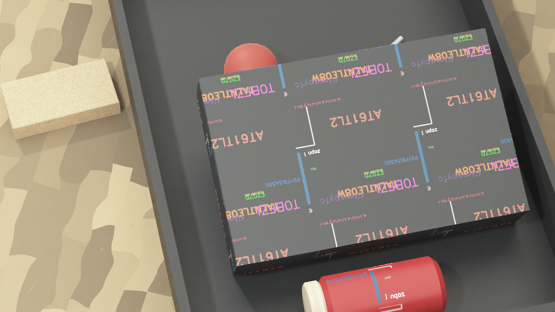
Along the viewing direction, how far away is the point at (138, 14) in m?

roughly 1.82 meters

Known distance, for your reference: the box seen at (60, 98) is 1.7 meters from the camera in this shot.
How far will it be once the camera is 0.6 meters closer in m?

1.1 meters

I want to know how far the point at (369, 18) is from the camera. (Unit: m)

roughly 1.79 meters

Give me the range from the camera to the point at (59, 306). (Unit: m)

roughly 1.59 meters

